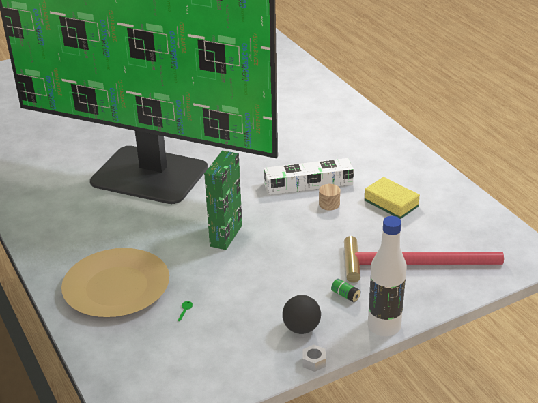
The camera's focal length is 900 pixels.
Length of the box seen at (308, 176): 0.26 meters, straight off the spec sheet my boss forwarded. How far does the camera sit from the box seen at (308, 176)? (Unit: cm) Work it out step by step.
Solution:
True span = 26.0 cm (from the question)
Endpoints: (264, 181), (353, 171)
Span in the image = √((353 − 264)² + (181 − 171)²) = 90 px
Distance = focal length × true span / span in the image = 900 × 26.0 / 90 = 260.0 cm
